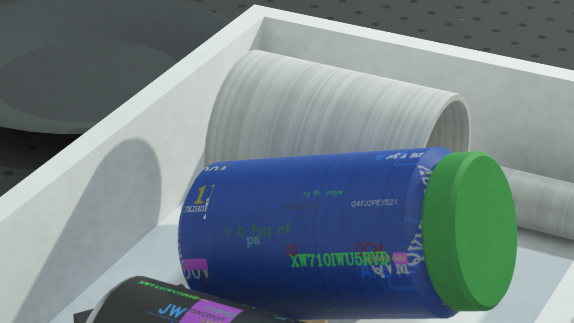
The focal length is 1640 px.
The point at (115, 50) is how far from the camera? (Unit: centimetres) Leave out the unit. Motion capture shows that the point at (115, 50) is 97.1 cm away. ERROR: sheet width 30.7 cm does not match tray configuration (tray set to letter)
97.1
